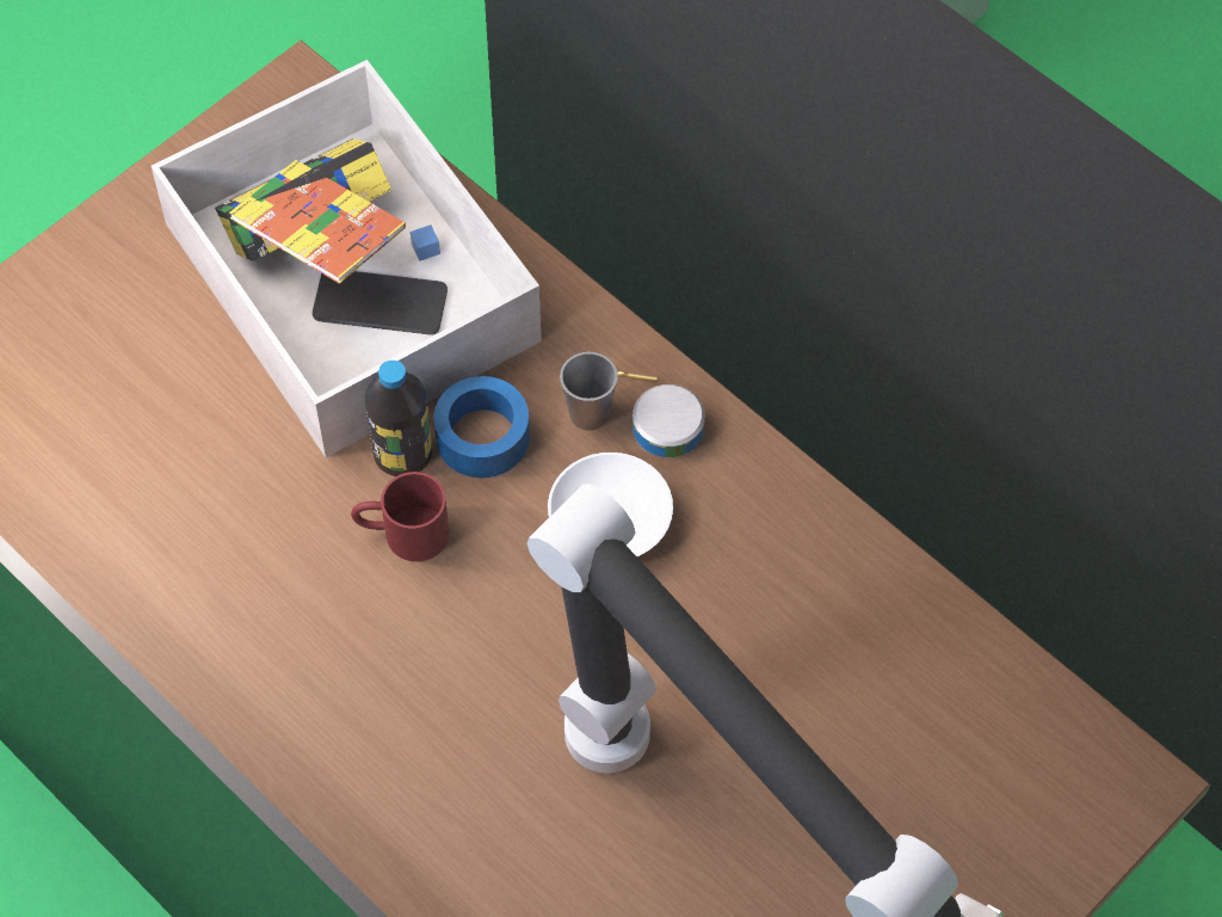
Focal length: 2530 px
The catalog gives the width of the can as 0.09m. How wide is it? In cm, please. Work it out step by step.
Real span = 9.0 cm (your figure)
So the width is 9.0 cm.
